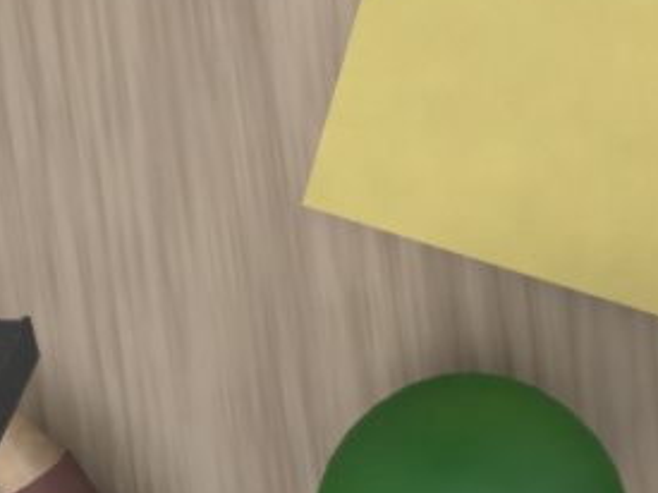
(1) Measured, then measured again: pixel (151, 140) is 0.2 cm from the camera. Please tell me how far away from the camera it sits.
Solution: I think there's been a mix-up: it looks like 0.196m, not 0.2 cm.
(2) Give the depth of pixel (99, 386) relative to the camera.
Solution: Looks like 0.209m.
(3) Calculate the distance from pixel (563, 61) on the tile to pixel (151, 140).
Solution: ~0.084m
